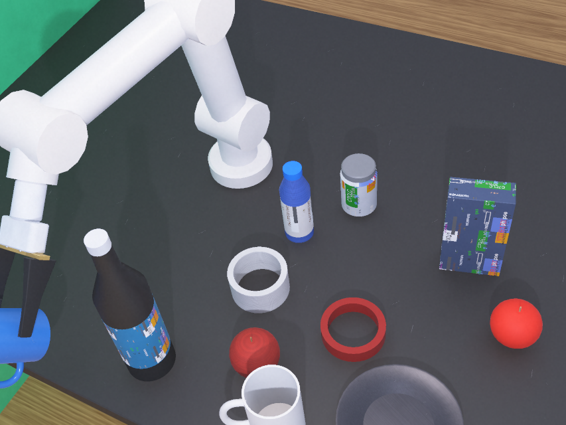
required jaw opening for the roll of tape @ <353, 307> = 9.6 centimeters
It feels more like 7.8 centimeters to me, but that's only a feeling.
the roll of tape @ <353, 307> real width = 9.6 centimeters
